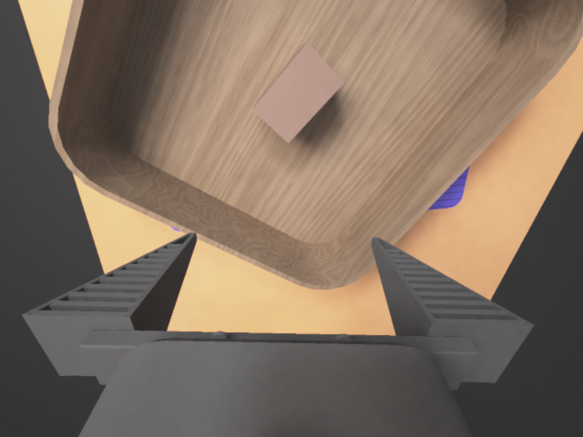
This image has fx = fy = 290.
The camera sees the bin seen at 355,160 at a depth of 303 mm.
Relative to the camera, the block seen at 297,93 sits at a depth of 225 mm.
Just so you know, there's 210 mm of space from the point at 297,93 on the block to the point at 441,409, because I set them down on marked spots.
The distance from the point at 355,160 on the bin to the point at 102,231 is 294 mm.
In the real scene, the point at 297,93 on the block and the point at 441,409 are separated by 210 mm, point to point.
